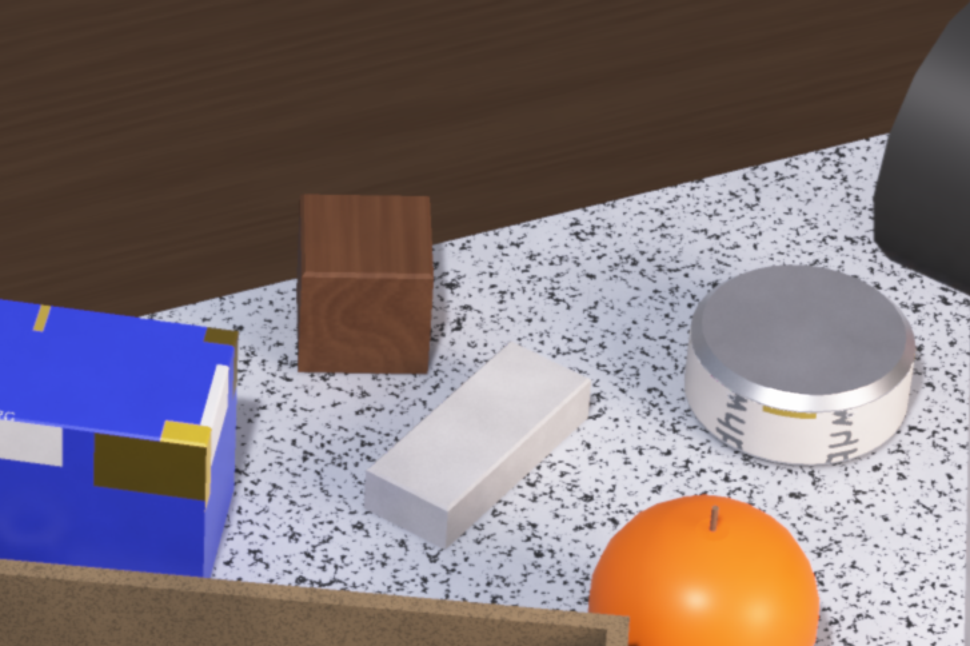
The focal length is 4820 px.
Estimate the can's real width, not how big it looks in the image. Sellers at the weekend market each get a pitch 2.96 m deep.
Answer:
About 0.08 m.
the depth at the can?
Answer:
The camera is 1.8 m from the can.
